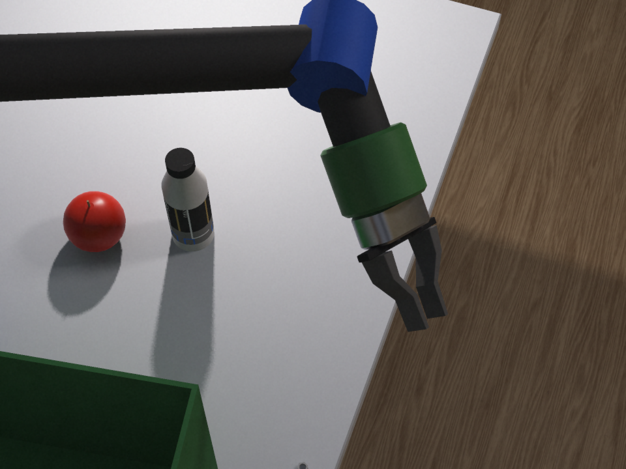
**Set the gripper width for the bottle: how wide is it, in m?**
0.047 meters

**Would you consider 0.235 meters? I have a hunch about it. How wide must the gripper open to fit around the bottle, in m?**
0.047 meters

